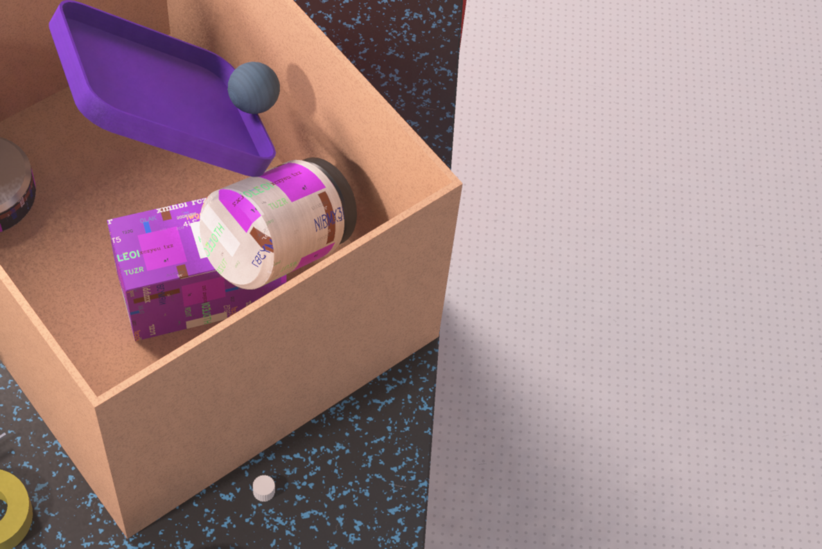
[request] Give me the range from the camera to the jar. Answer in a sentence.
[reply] The distance between the lens and the jar is 1115 millimeters.
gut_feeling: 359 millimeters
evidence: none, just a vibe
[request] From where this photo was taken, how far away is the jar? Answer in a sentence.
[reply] The jar has a depth from the camera of 1115 millimeters.
